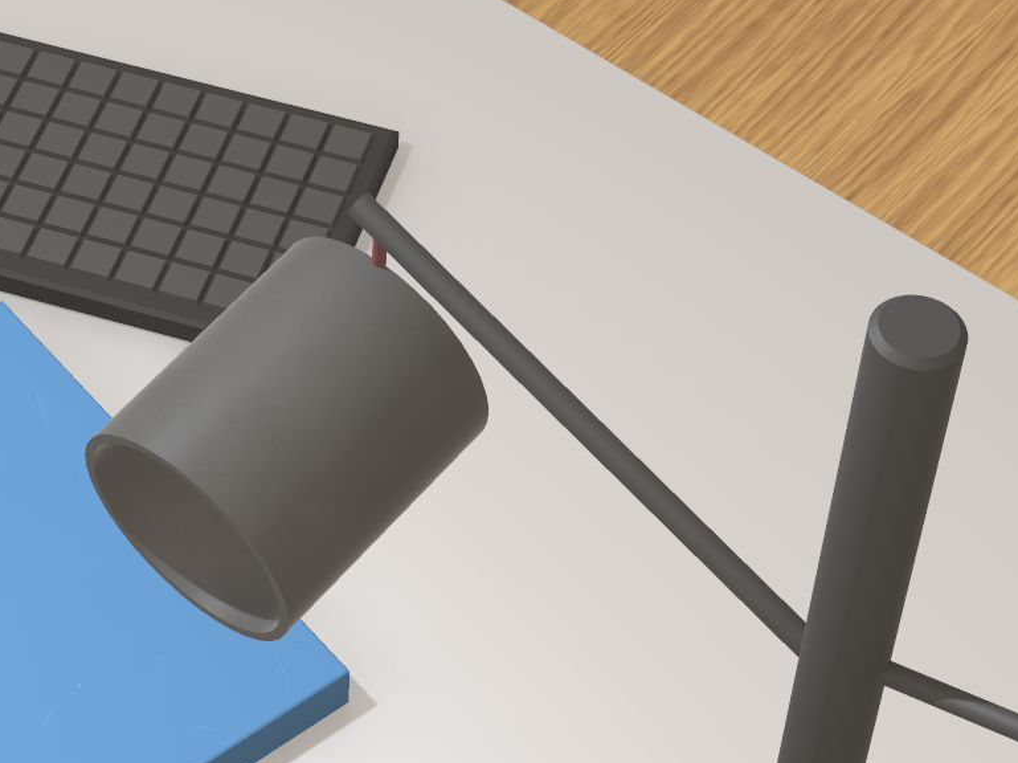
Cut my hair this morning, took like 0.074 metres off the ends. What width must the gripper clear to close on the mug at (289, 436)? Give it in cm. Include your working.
Depth ≈ 88.4 cm
Edges: (195, 339), (386, 531)
Size in pixels = √((386 − 195)² + (531 − 339)²) = 271 px
Focal length ≈ 3340 px
Actual size = depth × size in pixels / focal length = 88.4 × 271 / 3340 = 7.2 cm
